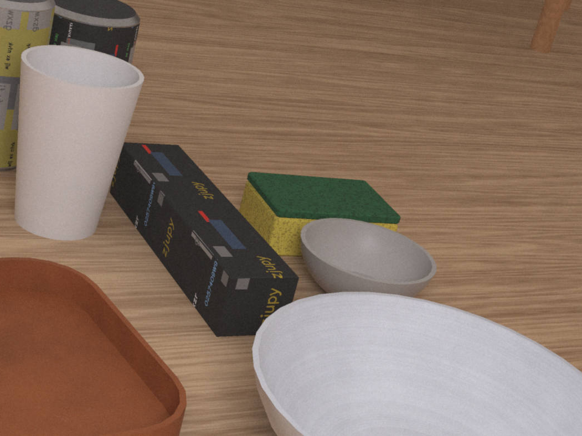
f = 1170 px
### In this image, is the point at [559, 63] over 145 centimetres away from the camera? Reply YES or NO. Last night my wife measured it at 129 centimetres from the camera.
NO.

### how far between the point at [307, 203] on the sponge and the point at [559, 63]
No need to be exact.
71 centimetres.

